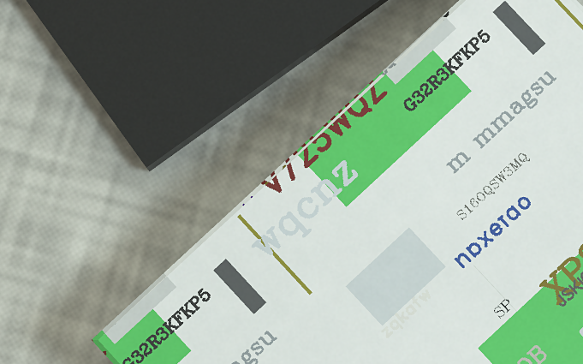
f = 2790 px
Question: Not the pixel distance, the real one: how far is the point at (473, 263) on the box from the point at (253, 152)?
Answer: 0.052 m

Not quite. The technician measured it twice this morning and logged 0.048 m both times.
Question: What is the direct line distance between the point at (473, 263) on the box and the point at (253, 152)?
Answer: 0.048 m

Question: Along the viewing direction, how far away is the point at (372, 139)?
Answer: 0.409 m

